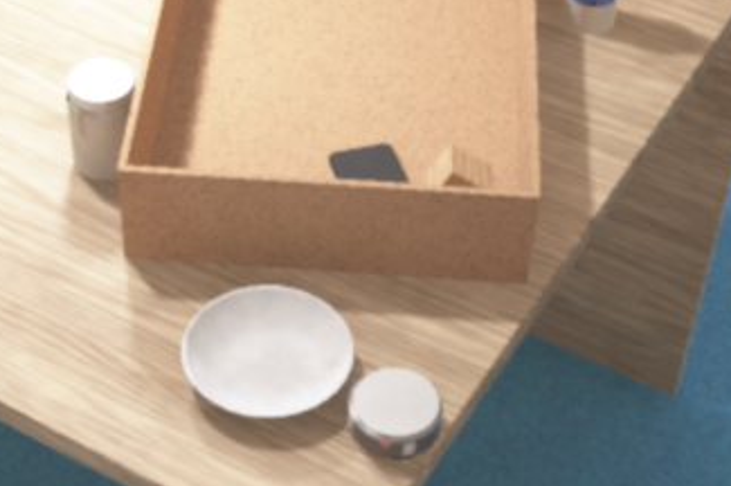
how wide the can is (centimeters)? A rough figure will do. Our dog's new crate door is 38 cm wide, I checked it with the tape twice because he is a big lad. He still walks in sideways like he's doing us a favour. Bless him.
8

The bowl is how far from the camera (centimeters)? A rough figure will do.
163

